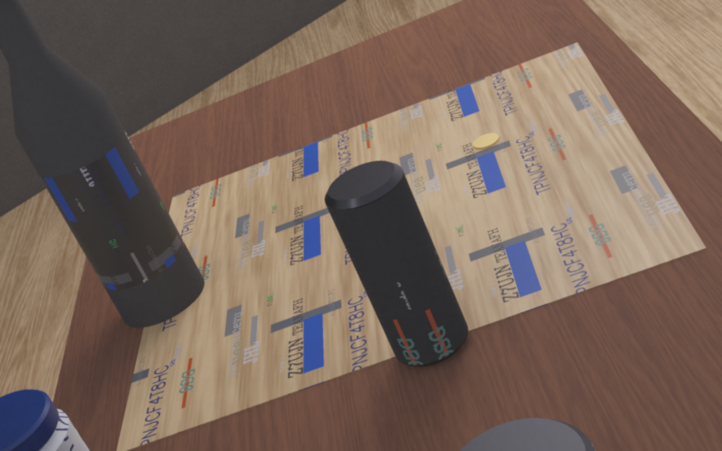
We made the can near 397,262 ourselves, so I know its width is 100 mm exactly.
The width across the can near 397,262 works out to 100 mm.
